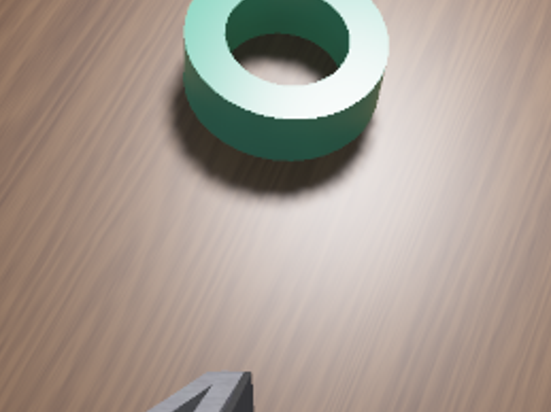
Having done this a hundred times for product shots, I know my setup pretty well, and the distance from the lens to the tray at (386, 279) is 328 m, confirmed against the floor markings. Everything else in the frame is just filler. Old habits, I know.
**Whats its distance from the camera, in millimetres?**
About 328 mm, going by the photo. Is 328 m a typo?

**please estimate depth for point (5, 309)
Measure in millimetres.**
317 mm

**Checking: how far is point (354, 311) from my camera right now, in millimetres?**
323 mm

